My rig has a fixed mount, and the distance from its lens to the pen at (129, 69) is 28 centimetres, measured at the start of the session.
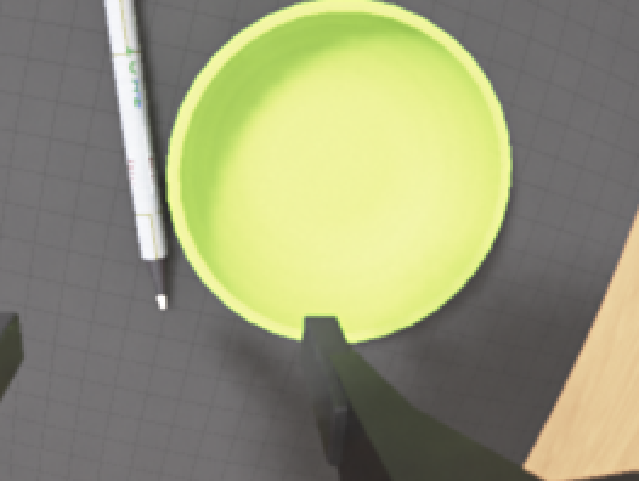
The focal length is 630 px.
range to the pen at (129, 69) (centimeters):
28
